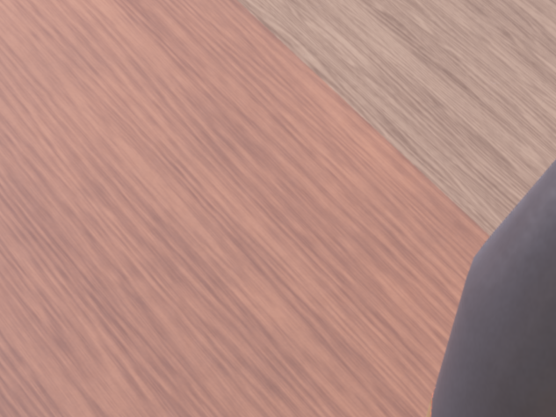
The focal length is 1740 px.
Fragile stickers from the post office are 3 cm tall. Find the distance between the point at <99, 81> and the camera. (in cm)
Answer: 52.8 cm
